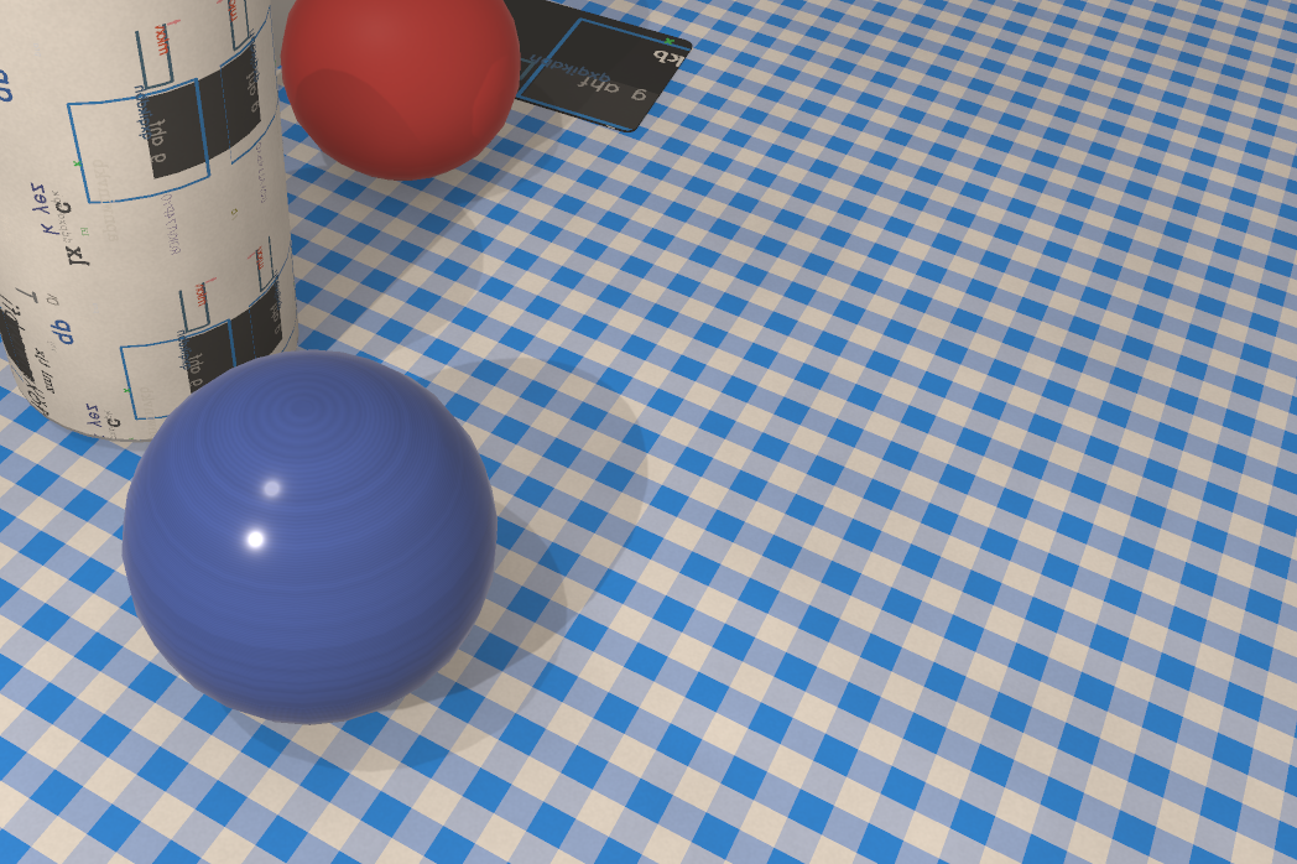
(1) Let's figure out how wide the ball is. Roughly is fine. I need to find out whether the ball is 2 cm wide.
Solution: 6 cm.
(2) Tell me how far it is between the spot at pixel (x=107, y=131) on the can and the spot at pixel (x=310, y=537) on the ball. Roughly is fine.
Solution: 8 cm.
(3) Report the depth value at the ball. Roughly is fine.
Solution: 22 cm.
